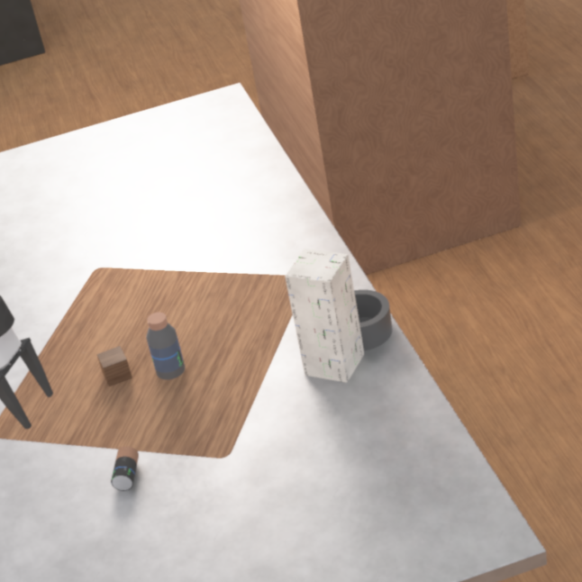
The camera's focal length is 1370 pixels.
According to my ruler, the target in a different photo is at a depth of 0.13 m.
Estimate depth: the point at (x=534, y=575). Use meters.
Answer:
2.62 m.
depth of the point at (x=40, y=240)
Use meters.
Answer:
2.6 m.
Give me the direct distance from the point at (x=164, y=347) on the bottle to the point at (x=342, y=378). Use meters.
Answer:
0.29 m.
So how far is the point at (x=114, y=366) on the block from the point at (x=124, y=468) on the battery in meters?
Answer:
0.24 m.
